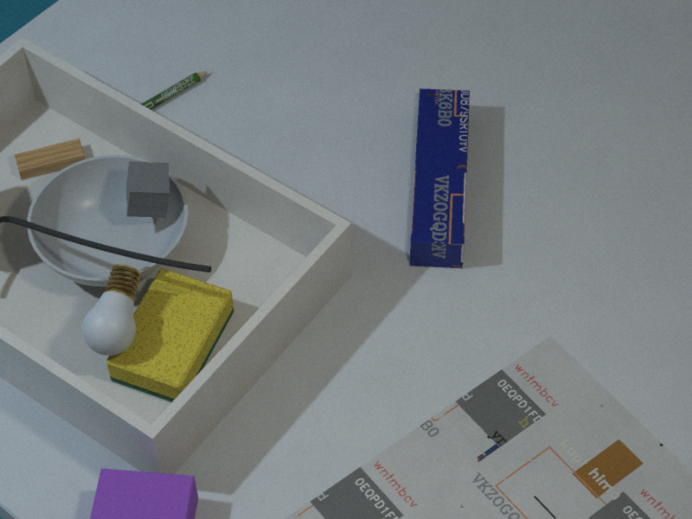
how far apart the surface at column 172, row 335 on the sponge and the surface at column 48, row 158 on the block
0.8 ft
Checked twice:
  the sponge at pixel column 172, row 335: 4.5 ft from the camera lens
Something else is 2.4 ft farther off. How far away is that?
6.9 ft
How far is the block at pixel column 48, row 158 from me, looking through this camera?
5 ft
